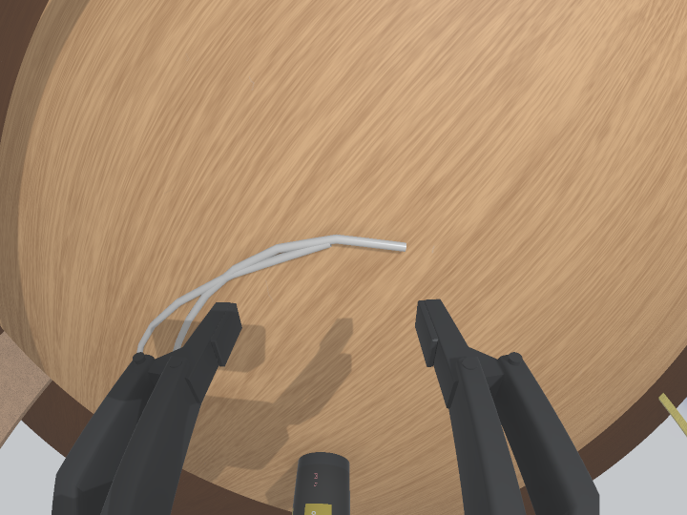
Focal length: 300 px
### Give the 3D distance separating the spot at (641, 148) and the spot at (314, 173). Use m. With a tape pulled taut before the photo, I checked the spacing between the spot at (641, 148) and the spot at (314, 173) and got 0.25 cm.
I think there's been a mix-up: it looks like 0.25 m, not 0.25 cm.

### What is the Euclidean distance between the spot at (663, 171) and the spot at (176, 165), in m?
Straight line: 0.374 m.

